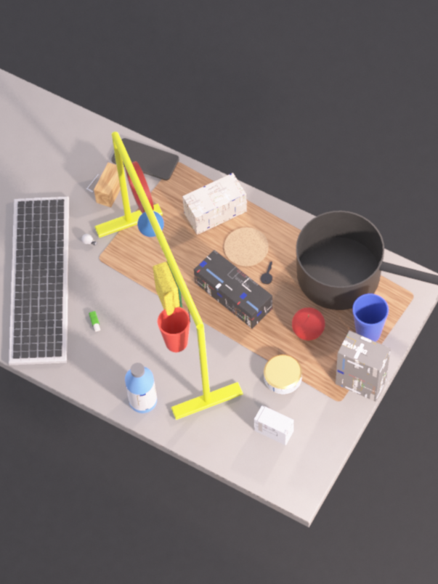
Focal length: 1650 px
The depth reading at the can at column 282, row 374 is 3.68 metres.
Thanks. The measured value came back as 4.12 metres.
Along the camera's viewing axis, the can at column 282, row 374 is 4.12 metres out.
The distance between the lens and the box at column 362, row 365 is 3.98 metres.
